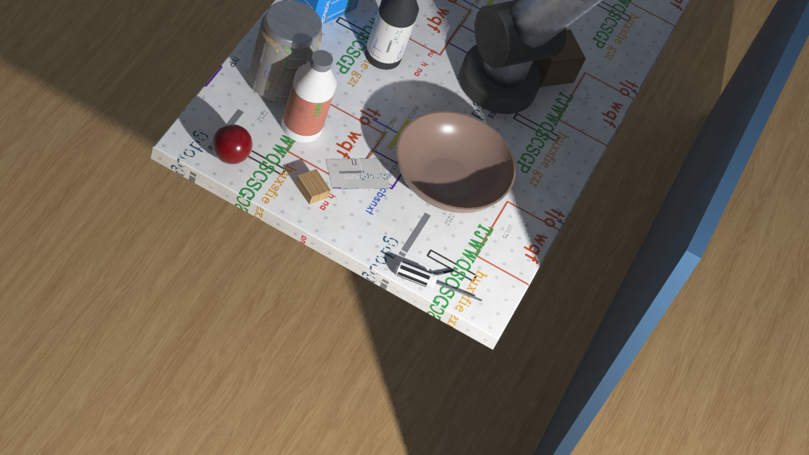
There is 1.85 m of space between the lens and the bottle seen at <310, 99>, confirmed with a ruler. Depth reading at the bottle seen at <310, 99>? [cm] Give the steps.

Distance = 185.0 cm, as given
There's nothing to calculate: the depth is 185.0 cm.
